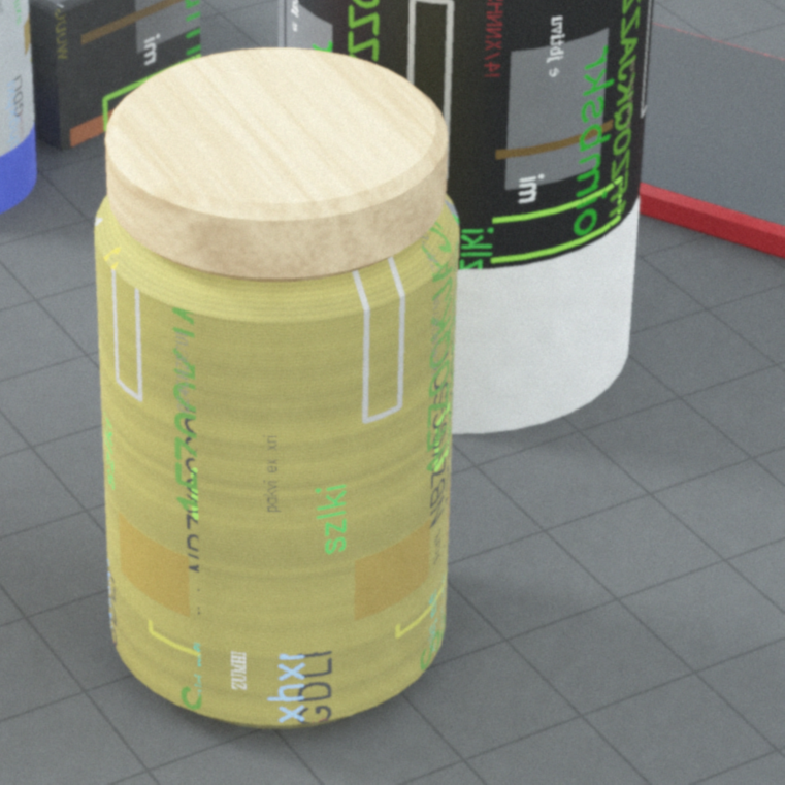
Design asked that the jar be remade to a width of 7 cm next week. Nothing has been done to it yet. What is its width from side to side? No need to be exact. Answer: Measured across, the jar comes to 6 cm.
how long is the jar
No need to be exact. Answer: Along its longest axis, the jar measures 12 cm.
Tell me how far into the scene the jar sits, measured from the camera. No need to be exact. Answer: Along the camera's viewing axis, the jar is 52 cm out.
